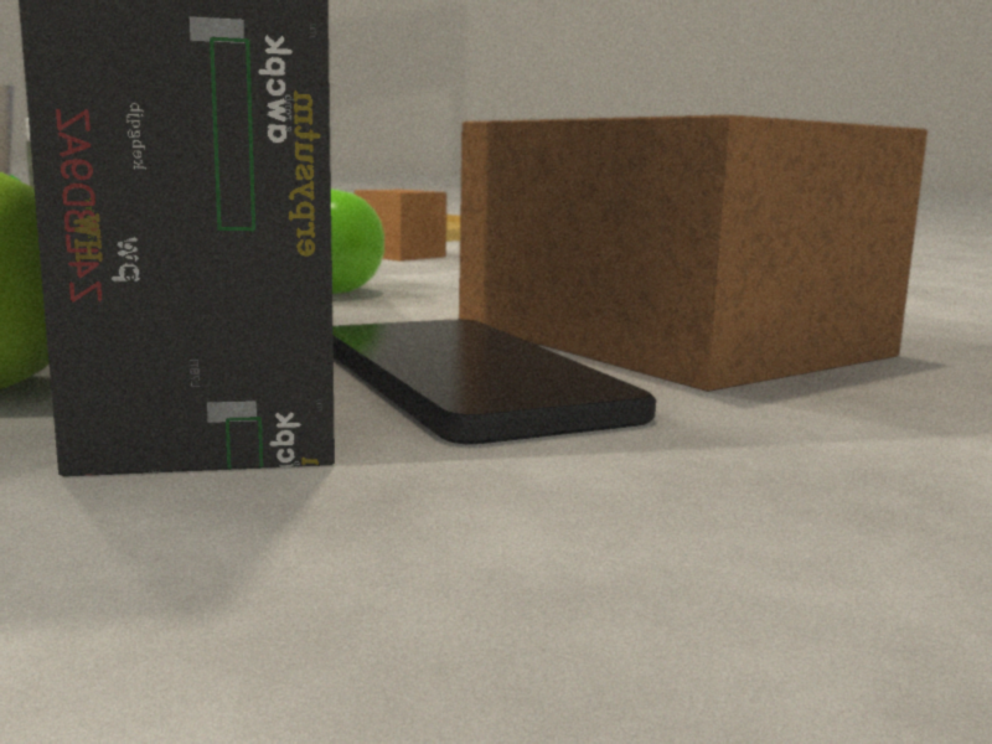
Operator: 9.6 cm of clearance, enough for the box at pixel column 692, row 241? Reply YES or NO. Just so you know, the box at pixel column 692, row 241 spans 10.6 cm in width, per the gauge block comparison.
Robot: NO
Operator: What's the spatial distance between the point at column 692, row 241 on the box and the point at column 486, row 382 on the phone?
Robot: 10.3 cm
